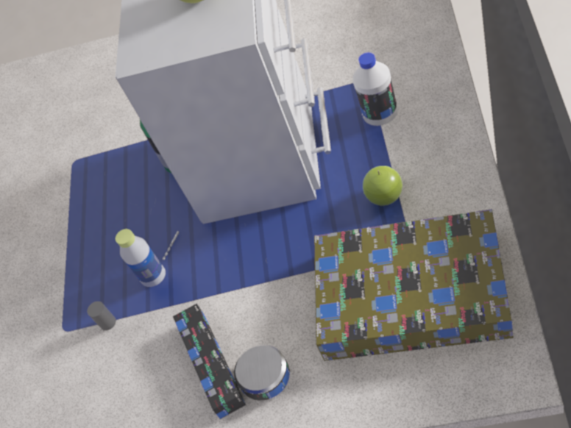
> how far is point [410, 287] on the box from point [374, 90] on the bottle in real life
0.4 meters
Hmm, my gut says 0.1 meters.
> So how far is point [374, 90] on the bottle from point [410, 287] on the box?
0.4 meters
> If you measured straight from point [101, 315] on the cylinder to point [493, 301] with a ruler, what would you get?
0.66 meters
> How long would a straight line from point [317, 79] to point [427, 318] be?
0.64 meters
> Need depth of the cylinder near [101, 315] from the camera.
1.44 meters
